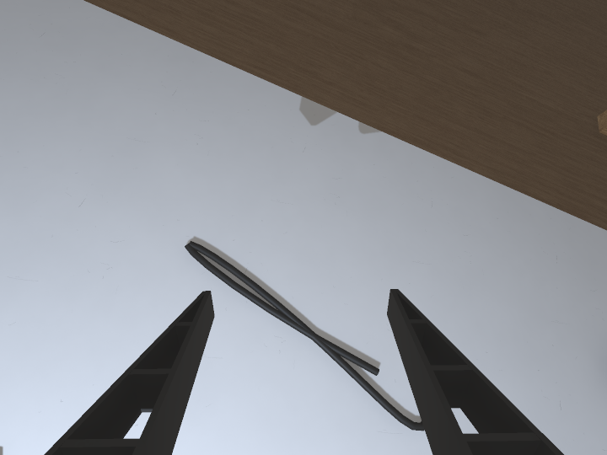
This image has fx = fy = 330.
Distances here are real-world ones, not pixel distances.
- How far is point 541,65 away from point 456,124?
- Roughly 1.006 metres.
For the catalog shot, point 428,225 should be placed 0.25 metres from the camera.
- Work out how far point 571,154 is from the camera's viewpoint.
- Roughly 1.827 metres.
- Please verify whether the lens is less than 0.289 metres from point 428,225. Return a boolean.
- False
